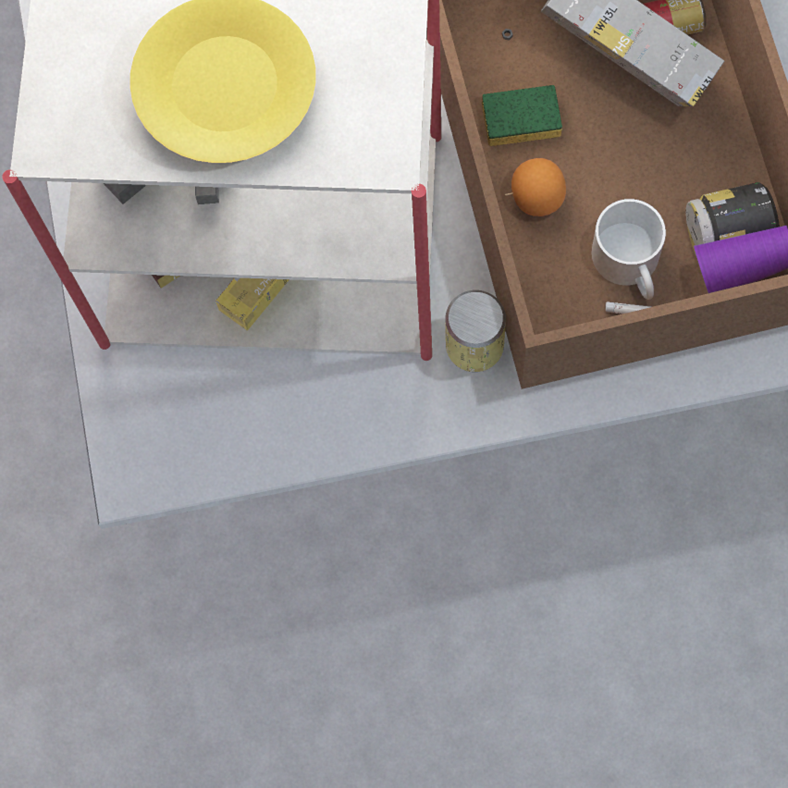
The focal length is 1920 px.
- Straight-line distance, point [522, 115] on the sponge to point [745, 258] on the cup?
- about 0.37 m
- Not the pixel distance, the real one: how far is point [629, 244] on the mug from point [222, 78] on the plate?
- about 0.71 m
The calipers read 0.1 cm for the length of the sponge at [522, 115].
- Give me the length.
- 0.1 cm can't be right. It looks like about 0.1 m.
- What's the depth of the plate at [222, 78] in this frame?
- about 1.94 m
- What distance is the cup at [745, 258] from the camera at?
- about 2.34 m
